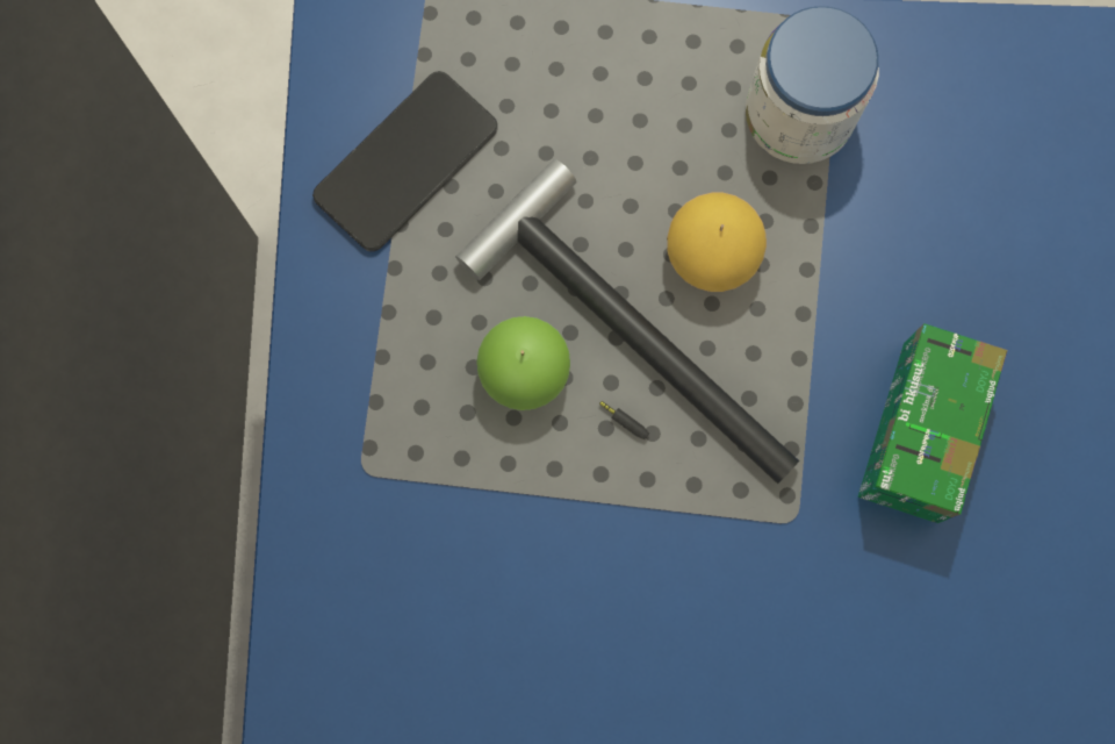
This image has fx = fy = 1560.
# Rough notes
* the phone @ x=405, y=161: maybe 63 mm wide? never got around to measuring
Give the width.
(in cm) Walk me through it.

Distance ≈ 124.6 cm
Opposite edges: (374, 129), (436, 192)
Size in the image = √((436 − 374)² + (192 − 129)²) = 88 px
True size = distance × size in the image ÷ focal length = 124.6 × 88 ÷ 1560 = 7.0 cm
